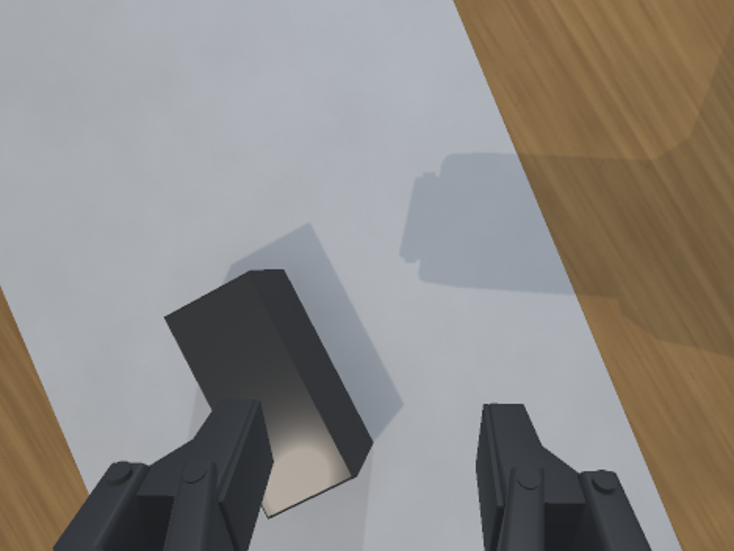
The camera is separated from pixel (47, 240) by 26.4 cm.
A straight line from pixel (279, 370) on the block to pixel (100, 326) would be 11.4 cm long.
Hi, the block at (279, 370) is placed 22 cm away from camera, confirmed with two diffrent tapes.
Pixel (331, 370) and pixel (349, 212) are 8.1 cm apart.
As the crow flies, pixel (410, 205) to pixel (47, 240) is 19.9 cm.
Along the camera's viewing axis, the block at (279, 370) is 22 cm out.
